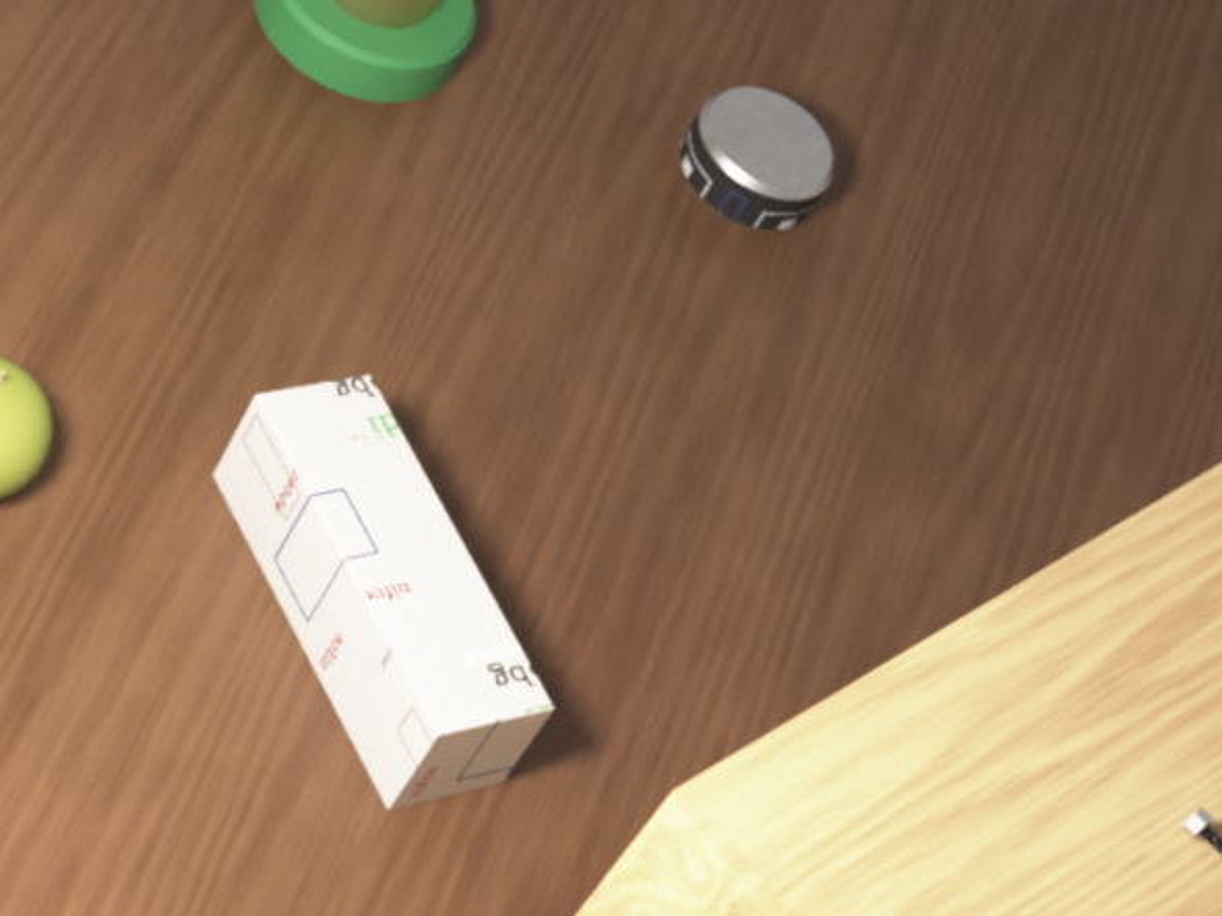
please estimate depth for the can 2.09 m
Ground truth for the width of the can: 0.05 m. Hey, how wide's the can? 0.05 m
